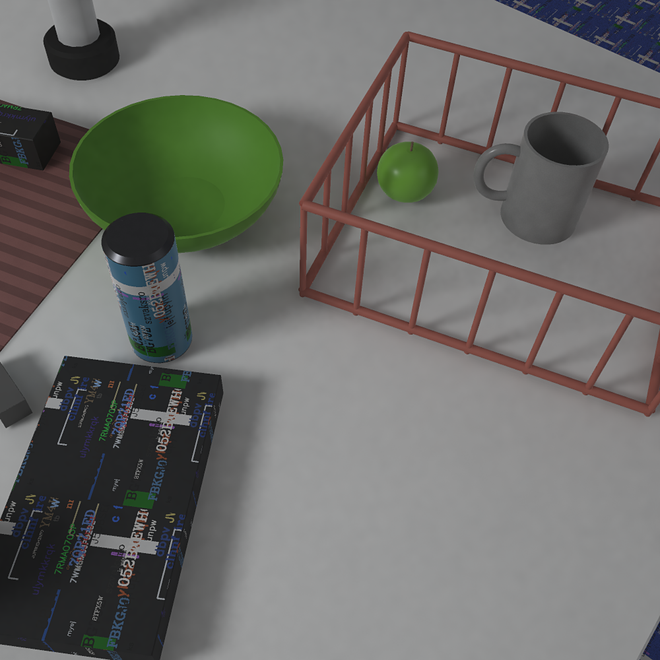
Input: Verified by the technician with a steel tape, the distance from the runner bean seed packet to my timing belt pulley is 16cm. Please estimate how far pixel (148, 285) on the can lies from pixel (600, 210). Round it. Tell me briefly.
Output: Straight-line distance, pixel (148, 285) on the can to pixel (600, 210): 47cm.
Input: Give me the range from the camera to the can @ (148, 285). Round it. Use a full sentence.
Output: The can @ (148, 285) is at a depth of 58cm.
